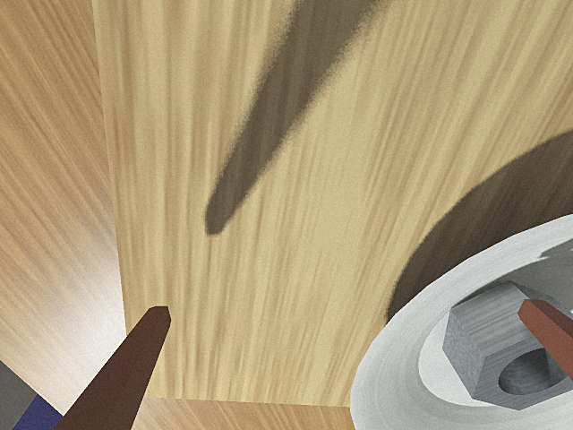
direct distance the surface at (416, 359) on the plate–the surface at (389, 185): 8.1 cm
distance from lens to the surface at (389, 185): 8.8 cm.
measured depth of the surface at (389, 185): 8.8 cm
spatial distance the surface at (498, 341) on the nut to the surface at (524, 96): 7.1 cm
